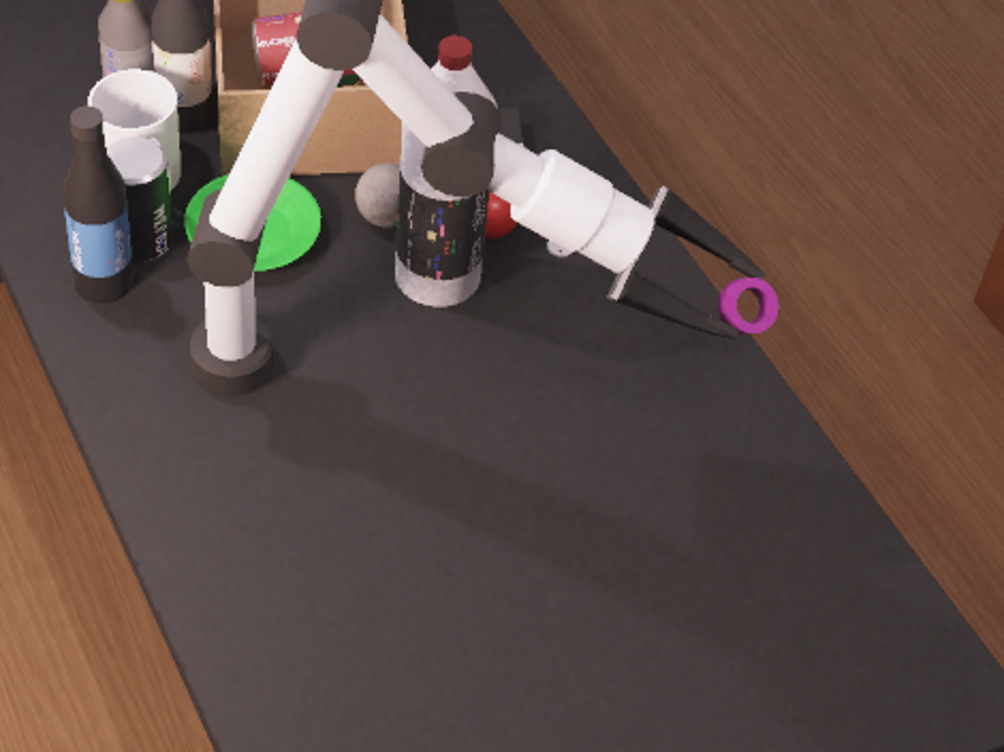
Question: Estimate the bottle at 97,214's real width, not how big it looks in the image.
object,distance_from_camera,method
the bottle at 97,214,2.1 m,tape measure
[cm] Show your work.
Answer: Distance ≈ 210.0 cm, as given
Opposite edges: (64, 207), (123, 202)
Span in pixels = √((123 - 64)² + (207 - 202)²) = 59 px
Focal length ≈ 2020 px
Actual span = distance × span in pixels / focal length = 210.0 × 59 / 2020 = 6.1 cm
